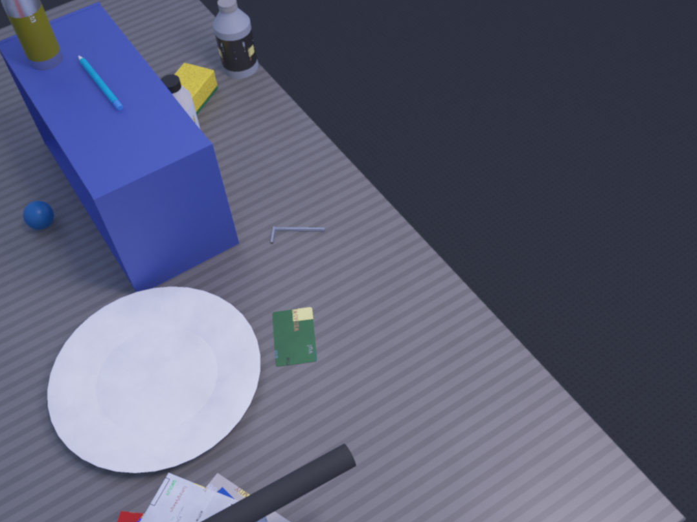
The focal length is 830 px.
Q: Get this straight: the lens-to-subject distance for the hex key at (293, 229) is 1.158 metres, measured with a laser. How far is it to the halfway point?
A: 0.579 metres.
